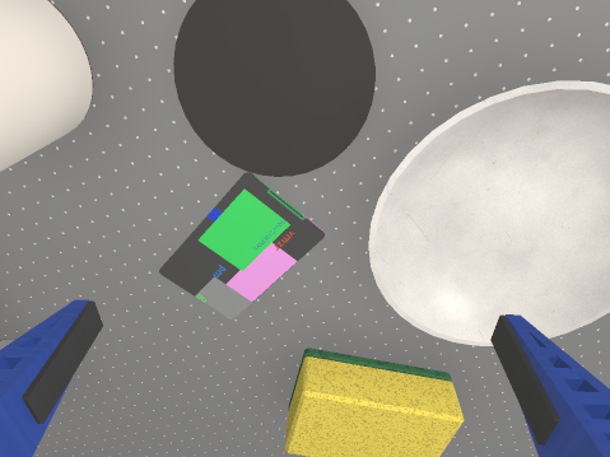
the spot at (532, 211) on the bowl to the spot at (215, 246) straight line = 6.4 inches
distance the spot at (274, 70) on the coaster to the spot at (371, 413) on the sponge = 7.6 inches
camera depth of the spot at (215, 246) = 8.7 inches
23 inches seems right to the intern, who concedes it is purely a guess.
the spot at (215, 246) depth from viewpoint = 8.7 inches
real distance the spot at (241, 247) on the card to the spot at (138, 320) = 3.6 inches
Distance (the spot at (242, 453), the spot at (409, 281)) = 8.7 inches
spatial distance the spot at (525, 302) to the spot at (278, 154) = 6.1 inches
